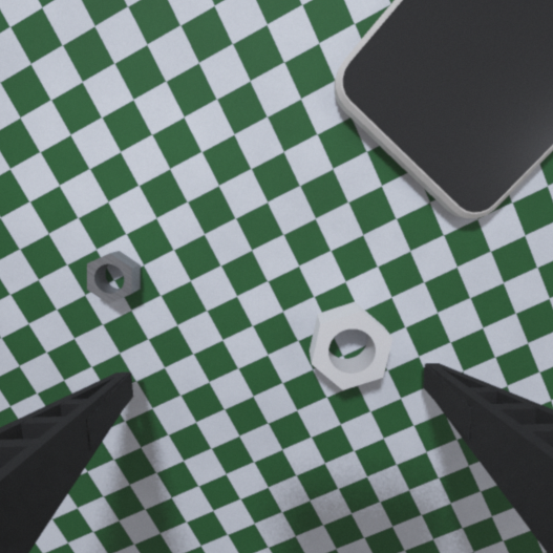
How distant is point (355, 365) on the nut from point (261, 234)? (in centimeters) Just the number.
5.9
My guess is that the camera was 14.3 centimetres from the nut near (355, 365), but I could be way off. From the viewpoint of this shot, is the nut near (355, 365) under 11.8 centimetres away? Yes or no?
no
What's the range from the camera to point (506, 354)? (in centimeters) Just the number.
15
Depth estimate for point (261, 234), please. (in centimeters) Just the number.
14.5
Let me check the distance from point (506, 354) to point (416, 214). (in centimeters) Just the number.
6.5
